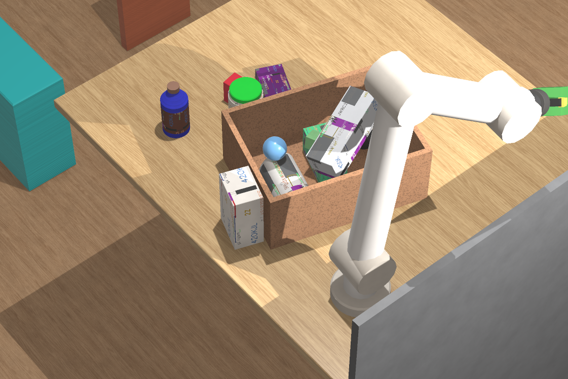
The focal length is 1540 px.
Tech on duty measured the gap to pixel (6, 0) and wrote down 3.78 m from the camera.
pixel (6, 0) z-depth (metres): 3.78
